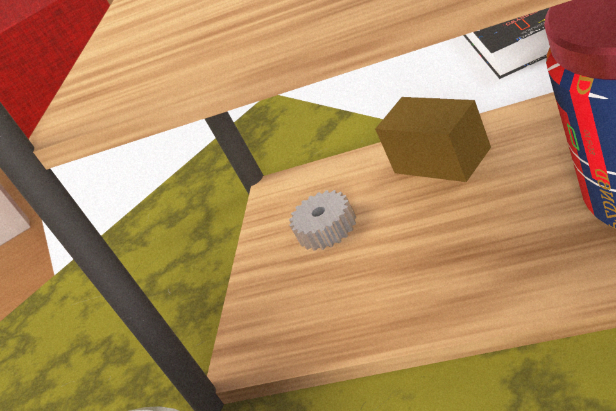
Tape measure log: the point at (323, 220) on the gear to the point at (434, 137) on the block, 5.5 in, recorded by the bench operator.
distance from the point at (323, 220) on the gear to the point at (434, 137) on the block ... 5.5 in
